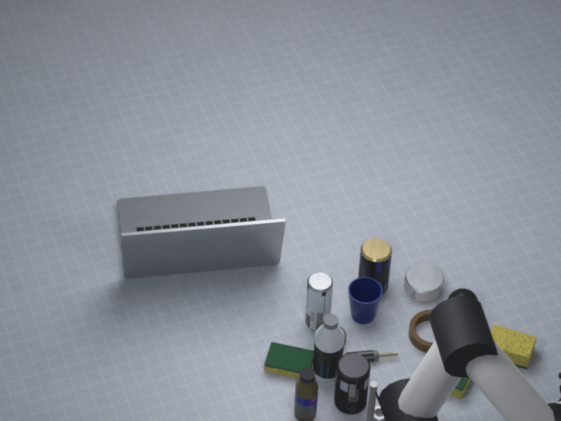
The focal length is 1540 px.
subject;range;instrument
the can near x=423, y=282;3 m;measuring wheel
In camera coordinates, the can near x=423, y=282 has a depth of 3 m.
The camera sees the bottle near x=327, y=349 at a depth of 2.79 m.
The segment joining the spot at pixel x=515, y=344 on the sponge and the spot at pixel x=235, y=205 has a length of 0.65 m.
